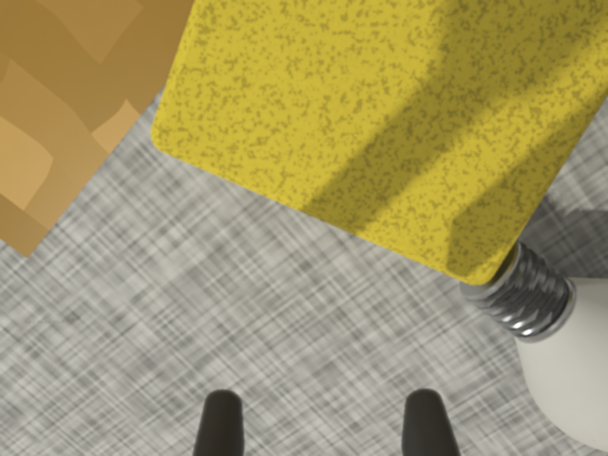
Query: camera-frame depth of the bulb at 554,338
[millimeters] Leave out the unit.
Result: 110
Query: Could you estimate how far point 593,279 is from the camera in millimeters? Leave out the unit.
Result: 118
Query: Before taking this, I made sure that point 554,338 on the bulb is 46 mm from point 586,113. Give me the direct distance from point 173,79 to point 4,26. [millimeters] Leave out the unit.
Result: 53
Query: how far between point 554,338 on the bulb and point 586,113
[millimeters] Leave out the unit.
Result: 46
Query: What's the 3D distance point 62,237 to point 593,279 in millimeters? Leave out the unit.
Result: 126
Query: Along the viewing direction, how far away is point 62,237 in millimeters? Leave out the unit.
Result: 136
